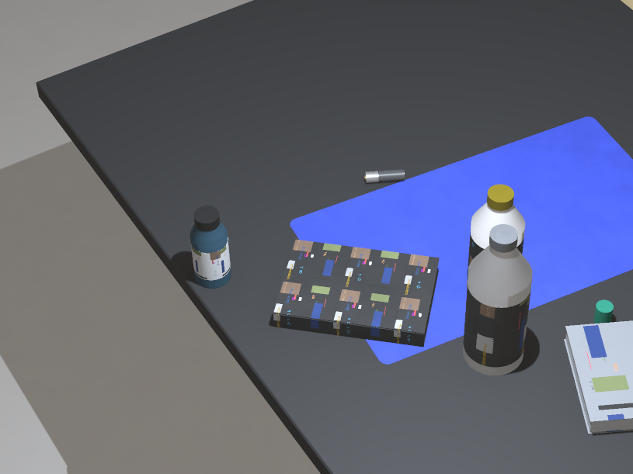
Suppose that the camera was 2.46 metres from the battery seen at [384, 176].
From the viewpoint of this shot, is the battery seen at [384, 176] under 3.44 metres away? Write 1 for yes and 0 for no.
1
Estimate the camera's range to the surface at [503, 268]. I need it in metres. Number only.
2.05
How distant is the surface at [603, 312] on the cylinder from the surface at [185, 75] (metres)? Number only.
0.9
